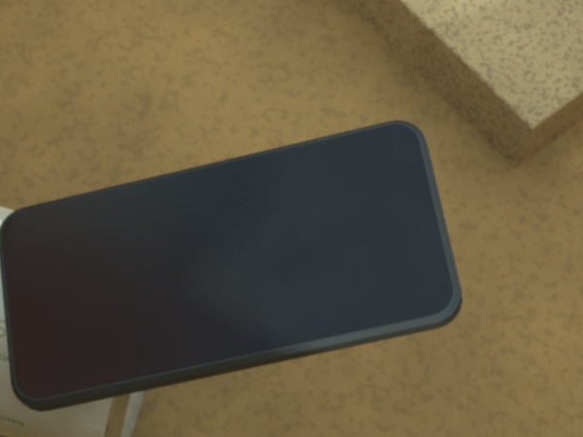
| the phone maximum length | 141 mm |
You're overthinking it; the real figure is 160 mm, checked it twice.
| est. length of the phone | 160 mm |
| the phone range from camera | 636 mm |
